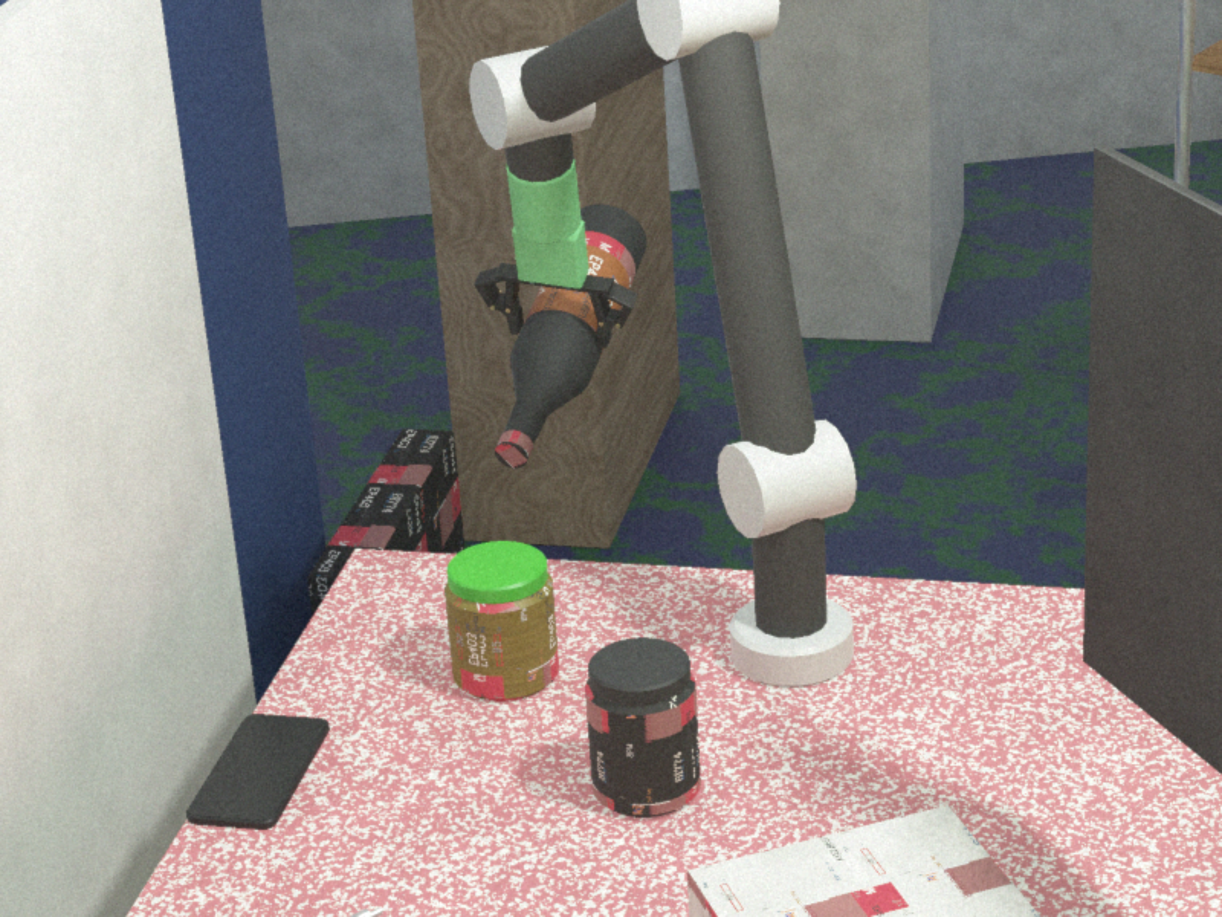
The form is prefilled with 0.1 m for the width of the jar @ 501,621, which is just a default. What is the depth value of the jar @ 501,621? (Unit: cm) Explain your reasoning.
Actual span ≈ 8.5 cm
Edges: (447, 626), (555, 615)
Apparent span = √((555 − 447)² + (626 − 615)²) = 109 px
Focal length ≈ 2730 px
Depth = focal length × actual span / apparent span = 2730 × 8.5 / 109 = 212.9 cm
